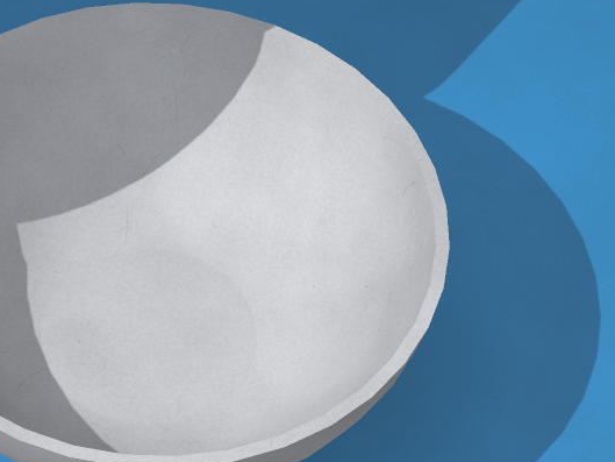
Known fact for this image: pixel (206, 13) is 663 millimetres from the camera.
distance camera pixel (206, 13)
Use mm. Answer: 663 millimetres
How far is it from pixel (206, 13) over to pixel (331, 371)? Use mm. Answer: 104 millimetres
